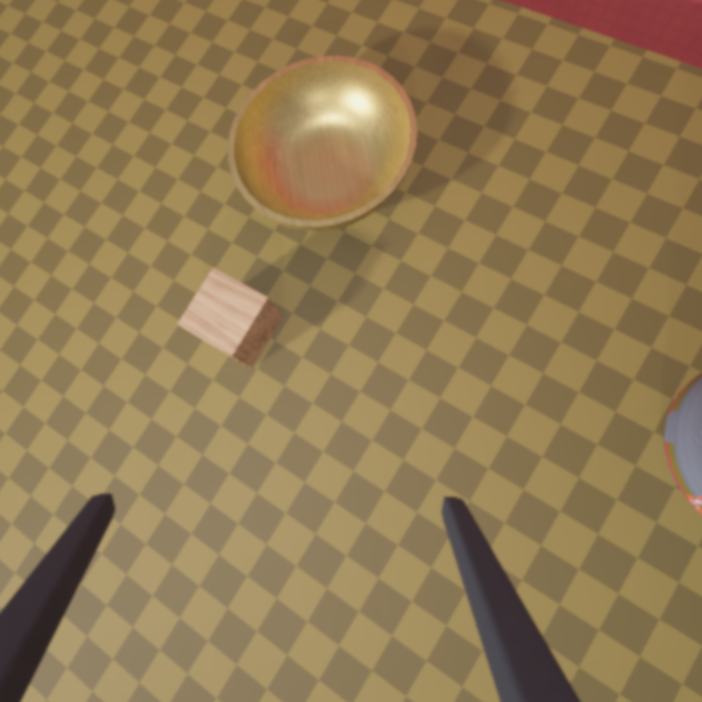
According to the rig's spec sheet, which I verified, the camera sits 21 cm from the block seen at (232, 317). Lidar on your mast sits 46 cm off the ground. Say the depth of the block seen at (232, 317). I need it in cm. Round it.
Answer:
21 cm
